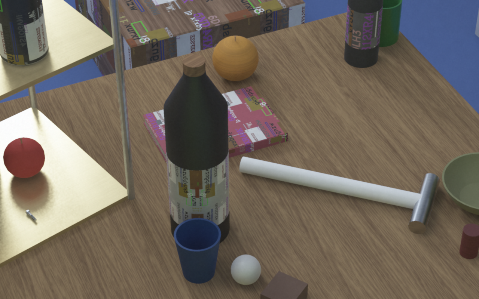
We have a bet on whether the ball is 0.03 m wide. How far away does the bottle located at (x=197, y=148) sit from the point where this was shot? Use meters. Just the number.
1.58
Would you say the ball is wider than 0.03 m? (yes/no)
Yes.
